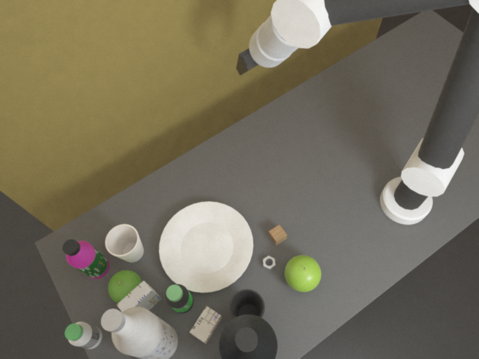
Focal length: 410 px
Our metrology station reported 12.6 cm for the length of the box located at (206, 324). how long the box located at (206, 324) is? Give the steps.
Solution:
Real size = 12.6 cm (as stated)
There's nothing to calculate: the length is 12.6 cm.
